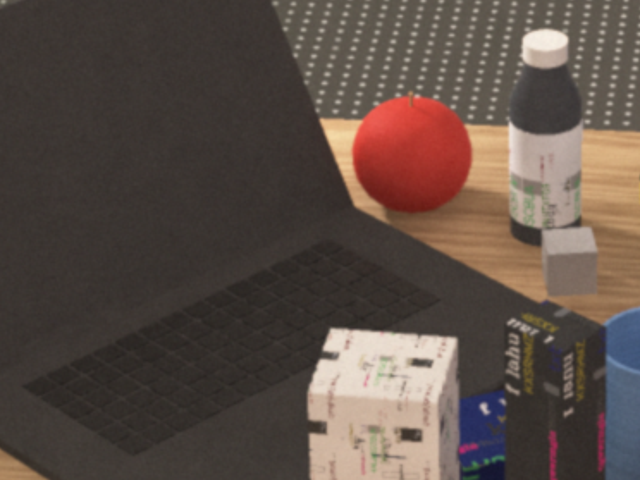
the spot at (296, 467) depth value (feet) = 7.4
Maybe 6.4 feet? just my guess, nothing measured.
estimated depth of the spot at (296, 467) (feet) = 7.4
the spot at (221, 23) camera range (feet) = 8.2
